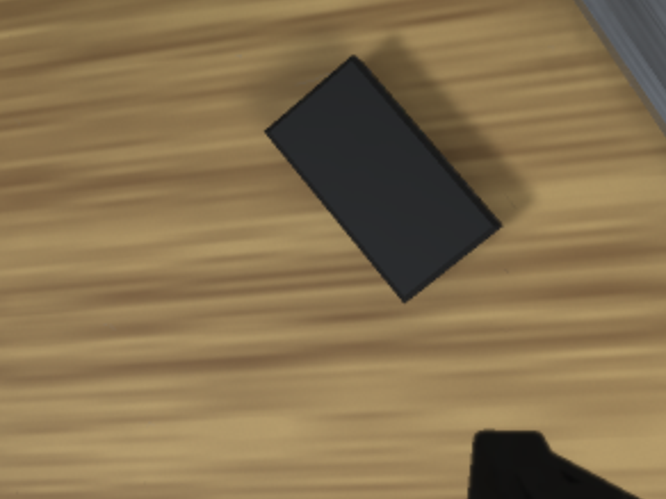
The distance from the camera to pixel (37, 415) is 13.3 inches.
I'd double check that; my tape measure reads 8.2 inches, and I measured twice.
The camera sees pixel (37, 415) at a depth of 8.2 inches.
